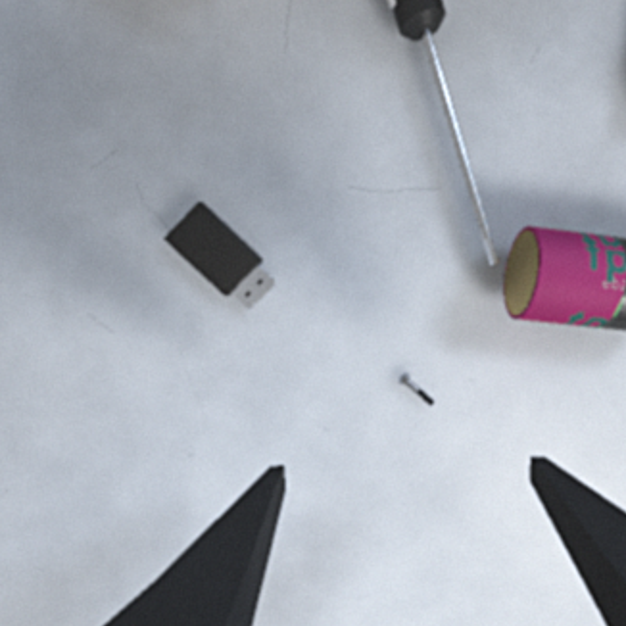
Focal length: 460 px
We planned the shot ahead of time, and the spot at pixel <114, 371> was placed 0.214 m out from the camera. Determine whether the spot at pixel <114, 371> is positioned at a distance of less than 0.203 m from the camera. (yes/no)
no

